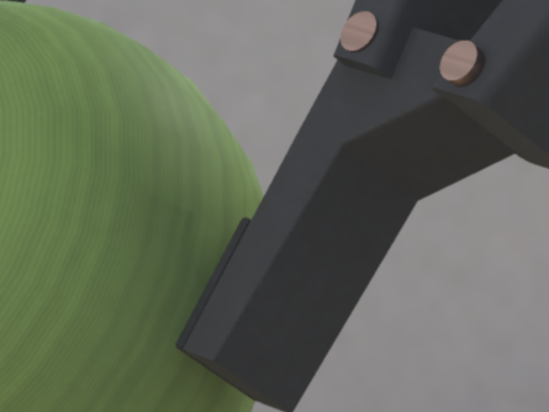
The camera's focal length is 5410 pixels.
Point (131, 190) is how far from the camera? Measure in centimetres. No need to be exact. 55 cm
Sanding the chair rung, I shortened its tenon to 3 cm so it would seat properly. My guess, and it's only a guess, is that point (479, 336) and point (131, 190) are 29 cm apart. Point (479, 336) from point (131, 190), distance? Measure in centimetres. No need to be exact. 90 cm
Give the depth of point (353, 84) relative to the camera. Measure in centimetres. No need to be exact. 56 cm
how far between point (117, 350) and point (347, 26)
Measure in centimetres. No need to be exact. 4 cm
